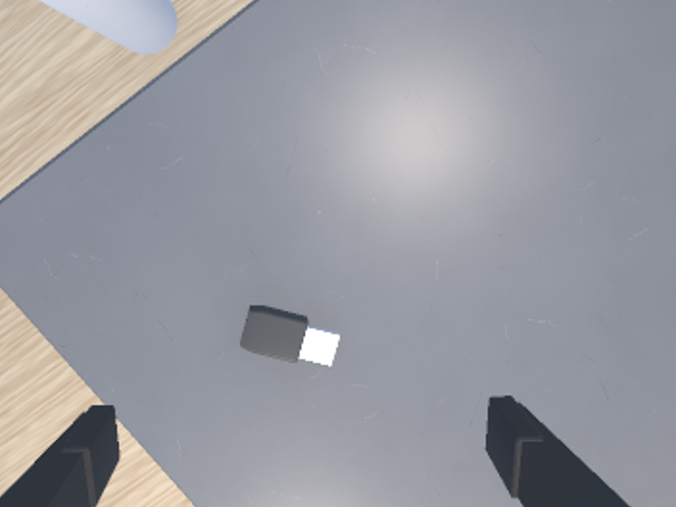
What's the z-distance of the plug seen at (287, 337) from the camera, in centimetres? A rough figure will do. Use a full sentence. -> Relative to the camera, the plug seen at (287, 337) sits at a depth of 28 centimetres.
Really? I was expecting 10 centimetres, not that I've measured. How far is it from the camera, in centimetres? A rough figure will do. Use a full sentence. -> The camera sees the plug seen at (287, 337) at a depth of 28 centimetres.
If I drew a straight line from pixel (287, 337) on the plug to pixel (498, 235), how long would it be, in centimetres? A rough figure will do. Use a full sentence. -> Taking depth into account, pixel (287, 337) on the plug and pixel (498, 235) are 11 centimetres apart.
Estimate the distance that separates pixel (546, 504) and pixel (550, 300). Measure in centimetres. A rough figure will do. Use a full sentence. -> The straight-line distance between pixel (546, 504) and pixel (550, 300) is 18 centimetres.
